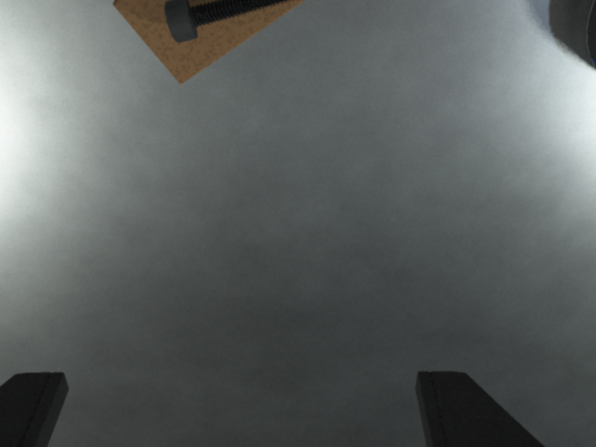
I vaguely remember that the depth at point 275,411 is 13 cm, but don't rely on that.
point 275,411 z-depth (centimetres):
49
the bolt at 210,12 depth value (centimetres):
23
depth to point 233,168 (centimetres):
35
